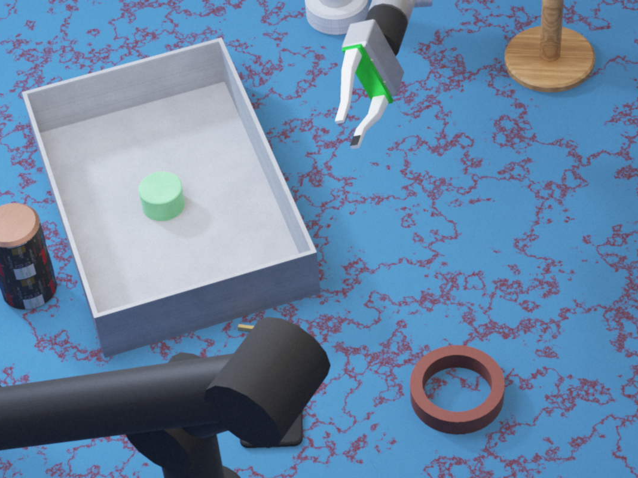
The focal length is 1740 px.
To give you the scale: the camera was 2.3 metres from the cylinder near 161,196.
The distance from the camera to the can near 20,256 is 2.2 metres.
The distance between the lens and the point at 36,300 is 2.2 metres.
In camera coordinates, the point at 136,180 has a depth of 2.4 metres.
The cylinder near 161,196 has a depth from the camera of 2.3 metres.
